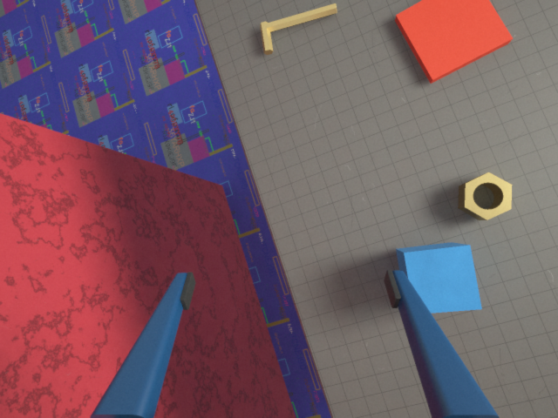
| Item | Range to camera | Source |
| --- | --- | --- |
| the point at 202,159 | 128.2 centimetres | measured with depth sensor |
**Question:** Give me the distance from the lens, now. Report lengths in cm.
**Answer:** It's 128.2 centimetres.

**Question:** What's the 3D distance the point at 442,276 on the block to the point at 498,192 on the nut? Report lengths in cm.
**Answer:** 8.7 centimetres

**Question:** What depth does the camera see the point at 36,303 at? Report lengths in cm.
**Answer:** It's 41.9 centimetres away.

